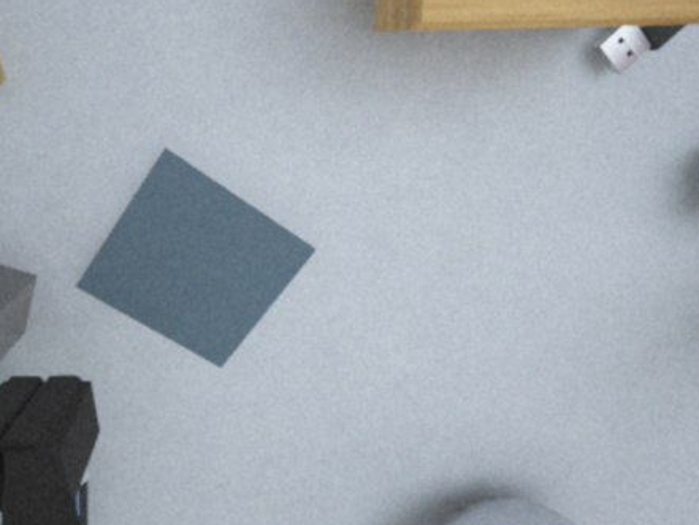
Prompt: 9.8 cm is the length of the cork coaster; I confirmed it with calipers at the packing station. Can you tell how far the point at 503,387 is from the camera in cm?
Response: 22.2

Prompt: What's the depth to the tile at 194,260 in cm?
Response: 17.9

